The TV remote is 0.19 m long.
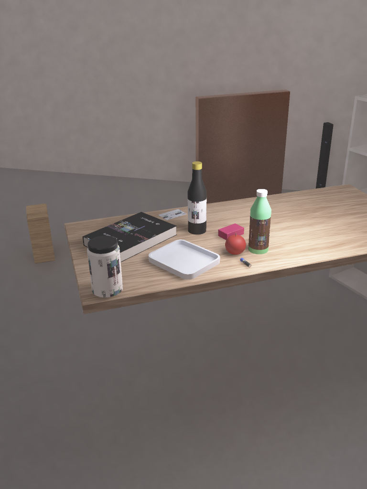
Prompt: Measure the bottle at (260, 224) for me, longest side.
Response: 0.2 m

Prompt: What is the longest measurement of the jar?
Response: 0.16 m

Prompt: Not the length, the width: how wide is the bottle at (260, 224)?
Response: 0.06 m

